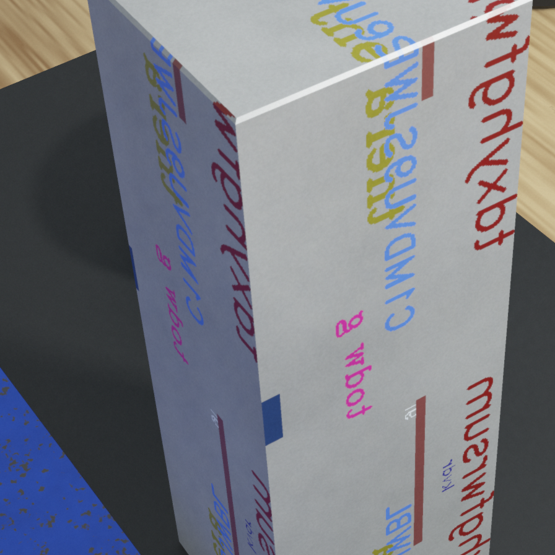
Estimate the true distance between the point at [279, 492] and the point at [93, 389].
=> Approximately 17.2 centimetres.
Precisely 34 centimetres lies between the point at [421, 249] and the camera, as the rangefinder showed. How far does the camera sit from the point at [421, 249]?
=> 34 centimetres.
